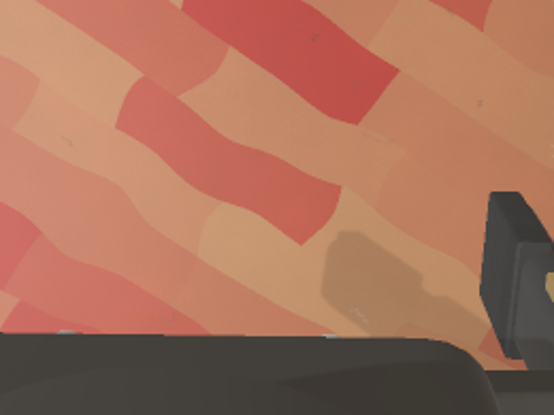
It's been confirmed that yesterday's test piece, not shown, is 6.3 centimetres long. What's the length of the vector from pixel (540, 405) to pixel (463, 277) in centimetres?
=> 17.5
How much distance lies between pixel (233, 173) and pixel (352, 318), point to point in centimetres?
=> 6.3
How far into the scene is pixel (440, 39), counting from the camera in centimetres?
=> 26.8
